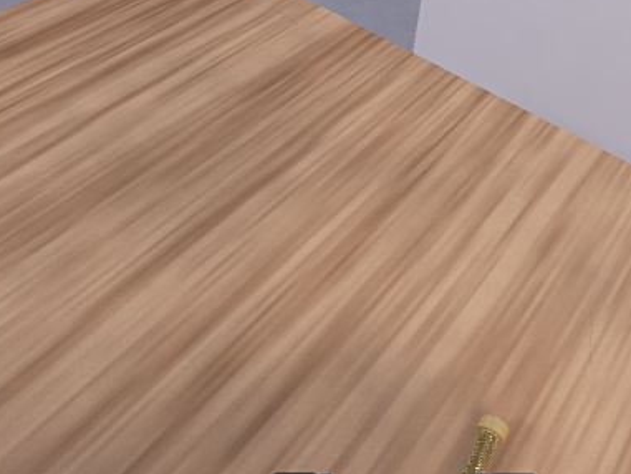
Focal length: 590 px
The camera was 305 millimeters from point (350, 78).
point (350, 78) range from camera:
305 millimeters
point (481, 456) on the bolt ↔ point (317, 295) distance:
82 millimeters
